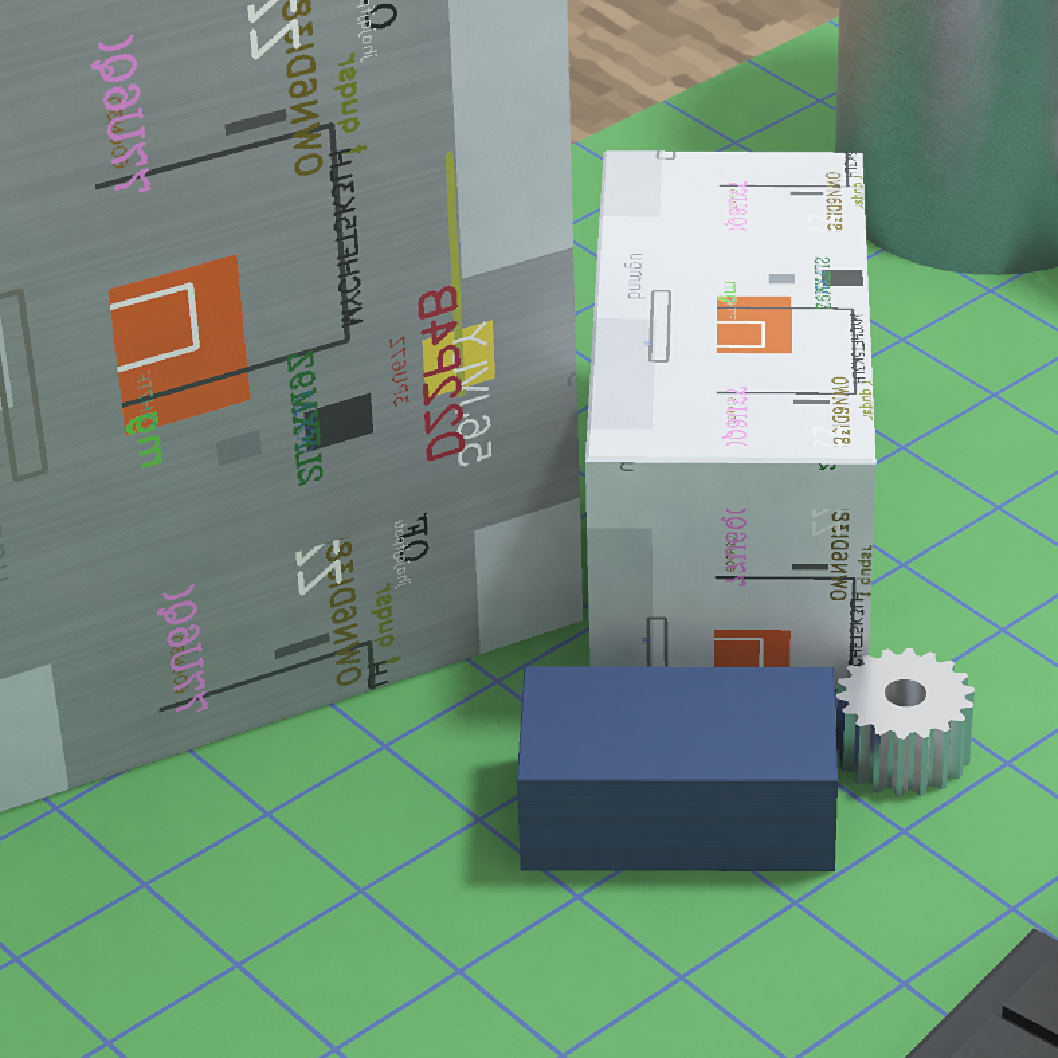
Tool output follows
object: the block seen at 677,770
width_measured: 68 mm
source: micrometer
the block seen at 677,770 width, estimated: 68 mm
